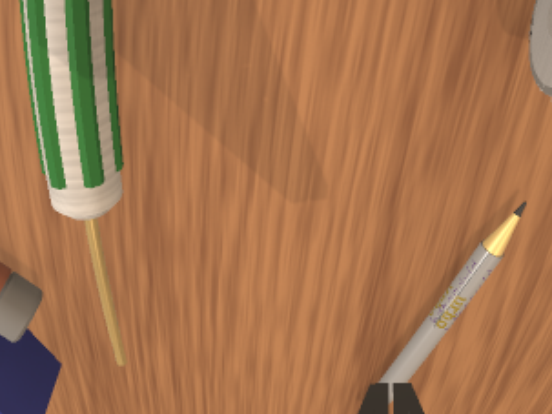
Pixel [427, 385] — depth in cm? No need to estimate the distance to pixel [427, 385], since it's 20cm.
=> 20cm
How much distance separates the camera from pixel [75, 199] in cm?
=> 13.7cm
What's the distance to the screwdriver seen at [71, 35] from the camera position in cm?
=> 11.6cm
